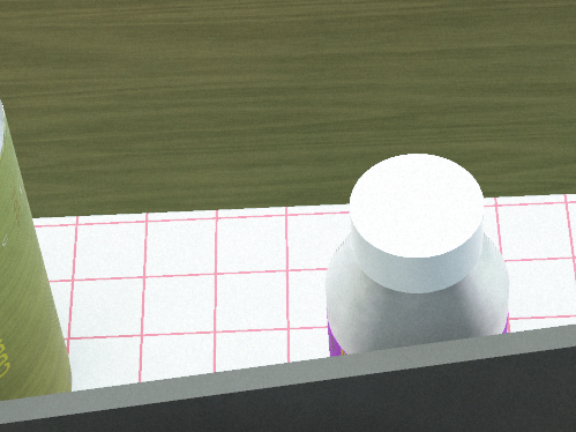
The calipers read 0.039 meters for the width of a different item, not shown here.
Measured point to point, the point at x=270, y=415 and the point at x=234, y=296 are 0.105 meters apart.
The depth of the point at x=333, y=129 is 1.038 meters.
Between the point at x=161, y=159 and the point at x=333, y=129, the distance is 0.099 meters.
